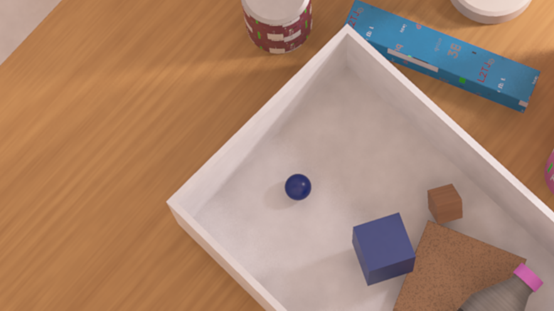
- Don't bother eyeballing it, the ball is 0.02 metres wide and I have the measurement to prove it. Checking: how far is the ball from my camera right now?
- 1.15 metres from the camera.
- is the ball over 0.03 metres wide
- No.
